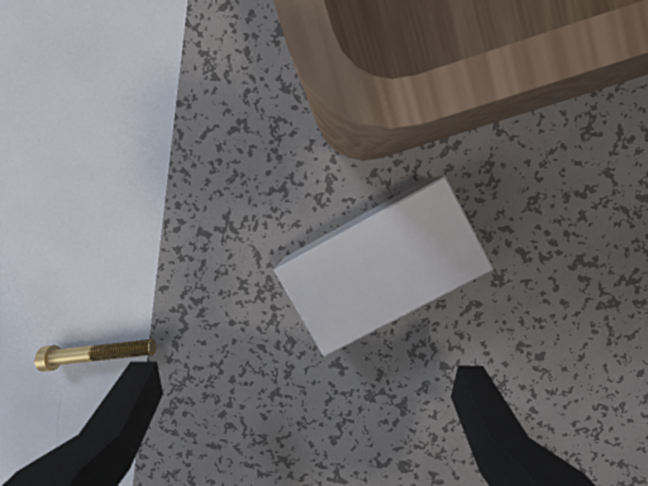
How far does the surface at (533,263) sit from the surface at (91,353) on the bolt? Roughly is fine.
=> 16 cm
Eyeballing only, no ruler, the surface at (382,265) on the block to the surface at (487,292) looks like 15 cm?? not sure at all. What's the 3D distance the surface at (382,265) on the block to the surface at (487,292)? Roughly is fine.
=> 5 cm
